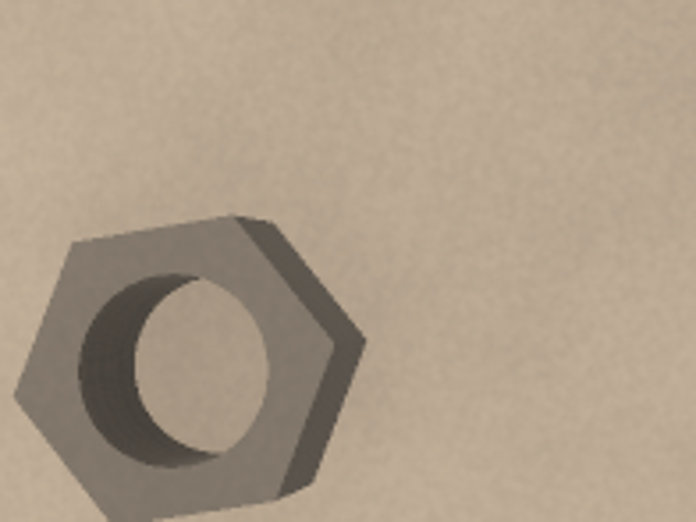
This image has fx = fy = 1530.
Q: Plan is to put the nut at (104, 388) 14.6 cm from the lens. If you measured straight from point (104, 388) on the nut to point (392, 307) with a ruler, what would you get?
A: 2.1 cm.
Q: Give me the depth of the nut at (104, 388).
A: 11.1 cm.
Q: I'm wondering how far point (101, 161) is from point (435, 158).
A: 2.5 cm.
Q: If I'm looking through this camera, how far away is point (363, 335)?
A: 11.3 cm.
